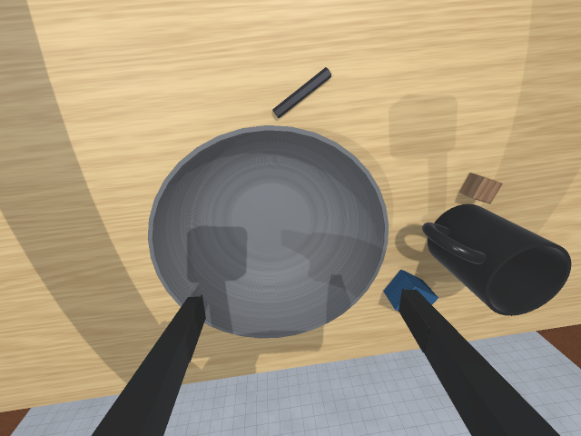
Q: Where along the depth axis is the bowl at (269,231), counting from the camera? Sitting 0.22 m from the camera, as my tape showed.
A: 0.22 m
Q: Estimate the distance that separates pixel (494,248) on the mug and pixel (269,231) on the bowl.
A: 0.16 m
